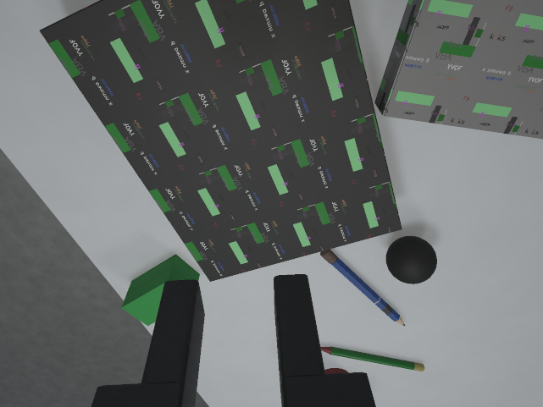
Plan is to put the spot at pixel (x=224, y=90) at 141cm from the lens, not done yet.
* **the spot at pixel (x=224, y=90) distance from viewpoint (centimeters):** 24
